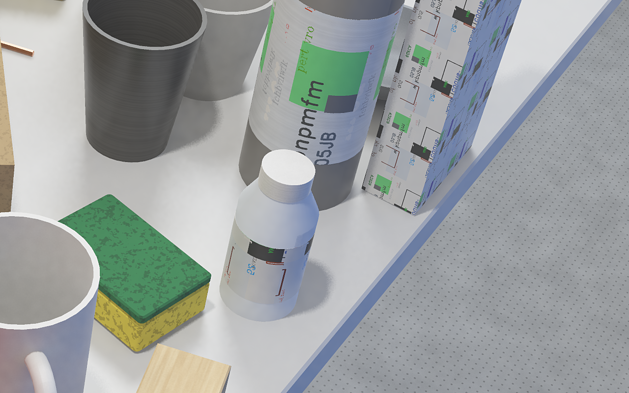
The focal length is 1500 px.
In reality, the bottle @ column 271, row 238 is 4.6 cm wide.
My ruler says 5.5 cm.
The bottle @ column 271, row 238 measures 5.5 cm across.
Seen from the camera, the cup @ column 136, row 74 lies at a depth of 108.2 cm.
